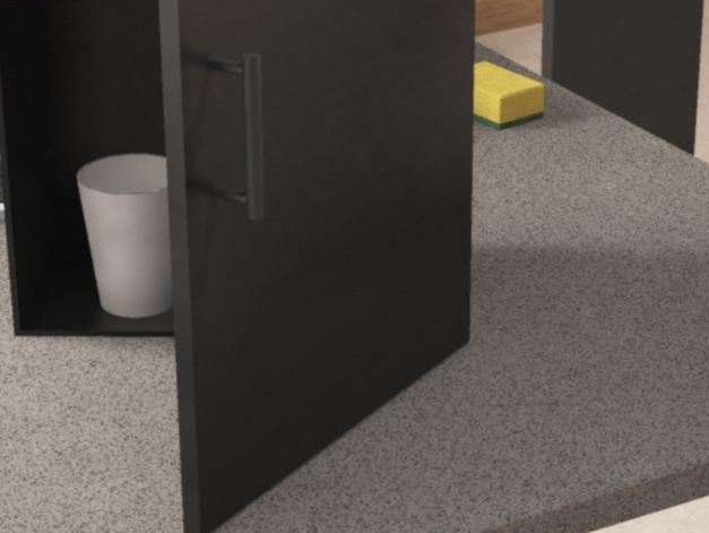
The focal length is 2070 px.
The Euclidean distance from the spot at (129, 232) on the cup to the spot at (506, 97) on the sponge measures 0.54 metres.
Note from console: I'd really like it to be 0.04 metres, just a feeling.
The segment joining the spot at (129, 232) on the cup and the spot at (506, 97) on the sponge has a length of 0.54 metres.
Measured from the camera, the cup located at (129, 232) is 1.59 metres away.
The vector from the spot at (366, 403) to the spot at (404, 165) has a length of 0.17 metres.
